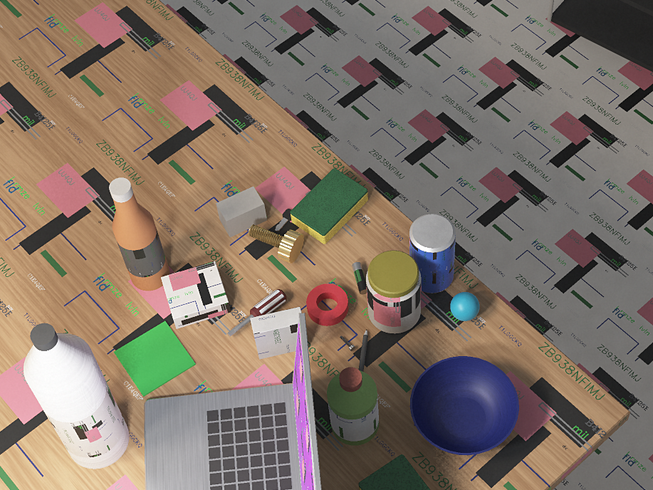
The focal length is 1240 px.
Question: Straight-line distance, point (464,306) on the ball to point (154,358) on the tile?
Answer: Approx. 0.46 m.

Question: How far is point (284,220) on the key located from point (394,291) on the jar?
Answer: Approx. 0.29 m.

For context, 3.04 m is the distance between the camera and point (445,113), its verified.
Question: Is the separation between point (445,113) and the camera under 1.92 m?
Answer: No.

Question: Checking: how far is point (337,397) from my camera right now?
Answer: Approx. 1.64 m.

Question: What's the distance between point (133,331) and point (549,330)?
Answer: Approx. 1.15 m.

